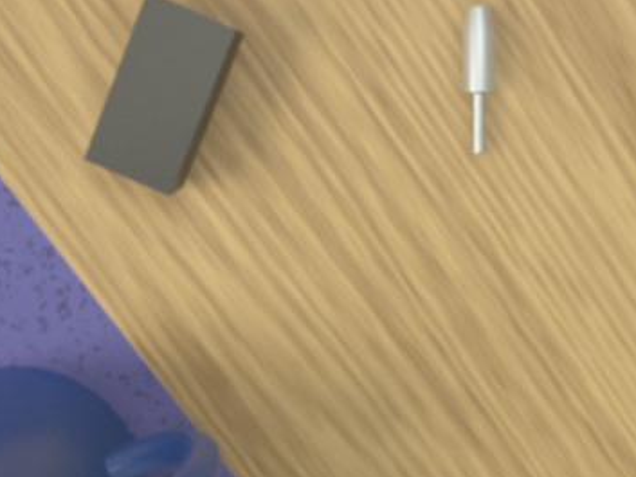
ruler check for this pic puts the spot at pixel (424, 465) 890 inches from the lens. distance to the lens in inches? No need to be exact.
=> Roughly 13 inches. The 890 inches figure must have the wrong number or unit.
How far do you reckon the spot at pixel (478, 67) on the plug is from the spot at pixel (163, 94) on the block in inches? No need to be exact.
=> approximately 3 inches
